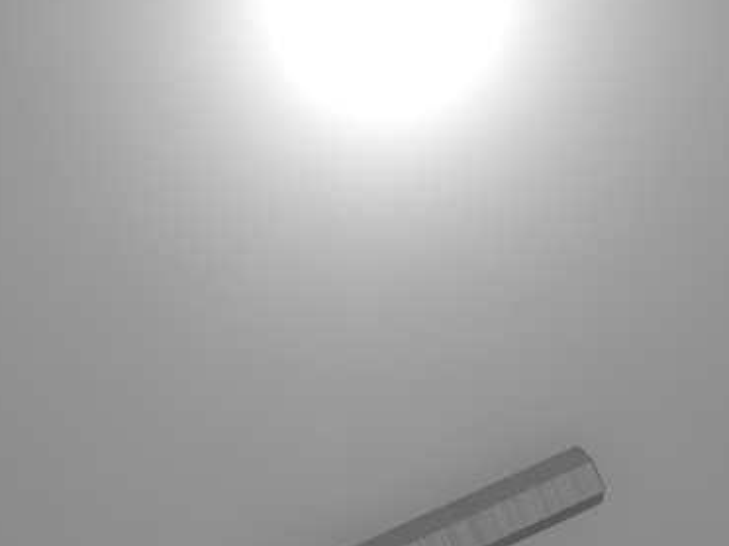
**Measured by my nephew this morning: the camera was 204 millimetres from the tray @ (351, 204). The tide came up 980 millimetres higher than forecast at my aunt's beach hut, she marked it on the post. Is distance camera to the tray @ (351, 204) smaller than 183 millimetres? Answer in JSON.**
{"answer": false}

